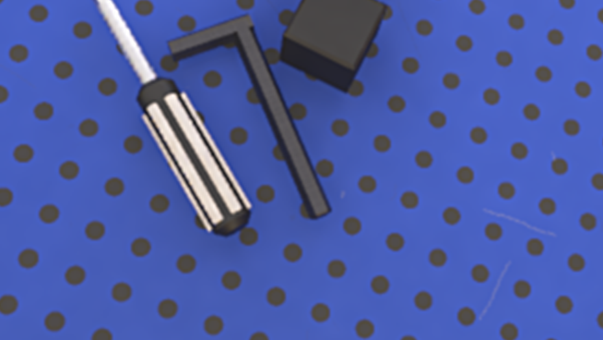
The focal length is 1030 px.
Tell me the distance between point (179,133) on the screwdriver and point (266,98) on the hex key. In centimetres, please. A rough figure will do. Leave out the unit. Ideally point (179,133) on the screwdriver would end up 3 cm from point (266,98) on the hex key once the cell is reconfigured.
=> 4
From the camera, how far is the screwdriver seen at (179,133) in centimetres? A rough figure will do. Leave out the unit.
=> 40
